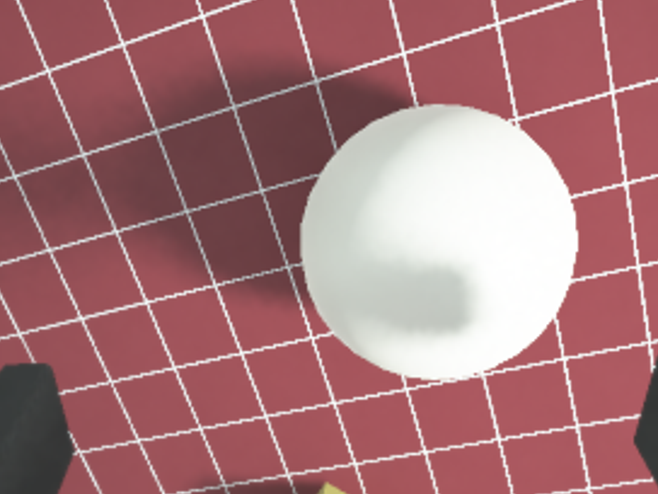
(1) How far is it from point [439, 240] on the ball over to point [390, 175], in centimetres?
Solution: 1.5 centimeters
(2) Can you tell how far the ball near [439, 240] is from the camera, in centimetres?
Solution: 12.8 centimeters
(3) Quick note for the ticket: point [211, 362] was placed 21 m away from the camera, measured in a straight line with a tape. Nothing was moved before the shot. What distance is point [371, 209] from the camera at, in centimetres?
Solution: 13.3 centimeters
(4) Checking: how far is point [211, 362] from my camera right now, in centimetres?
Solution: I think there's been a mix-up: it looks like 20.6 centimeters, not 21 m.
